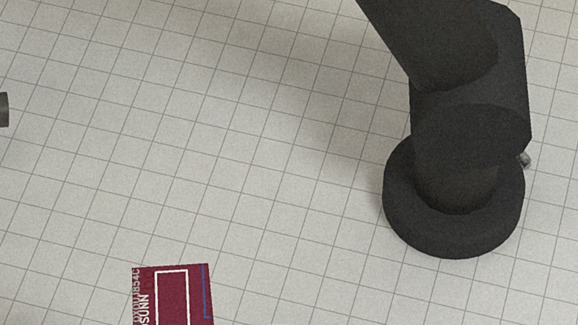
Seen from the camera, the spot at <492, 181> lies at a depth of 4.6 ft.
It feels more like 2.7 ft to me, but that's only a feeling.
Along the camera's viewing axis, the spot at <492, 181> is 4.6 ft out.
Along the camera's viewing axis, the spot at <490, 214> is 4.6 ft out.
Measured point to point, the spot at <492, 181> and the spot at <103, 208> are 1.1 ft apart.
